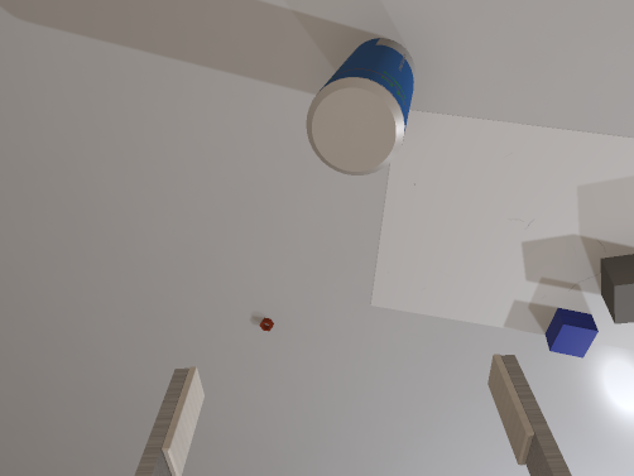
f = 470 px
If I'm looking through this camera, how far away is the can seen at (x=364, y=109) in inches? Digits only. 10
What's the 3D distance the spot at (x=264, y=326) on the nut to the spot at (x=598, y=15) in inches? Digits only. 16
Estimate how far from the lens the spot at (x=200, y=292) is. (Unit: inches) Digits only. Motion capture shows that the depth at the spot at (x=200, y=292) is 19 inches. 19
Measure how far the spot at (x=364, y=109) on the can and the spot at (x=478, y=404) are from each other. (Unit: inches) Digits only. 15
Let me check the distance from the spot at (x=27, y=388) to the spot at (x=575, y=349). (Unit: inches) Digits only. 26
